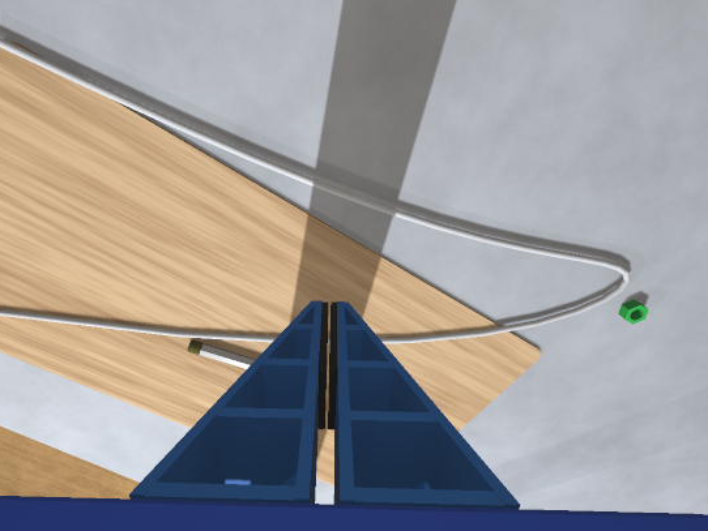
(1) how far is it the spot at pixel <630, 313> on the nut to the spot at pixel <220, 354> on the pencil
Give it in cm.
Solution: 33 cm
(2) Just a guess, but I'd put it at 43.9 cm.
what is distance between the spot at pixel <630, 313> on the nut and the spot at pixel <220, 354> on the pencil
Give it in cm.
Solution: 33 cm
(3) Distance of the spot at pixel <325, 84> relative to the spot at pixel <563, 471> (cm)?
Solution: 44.4 cm
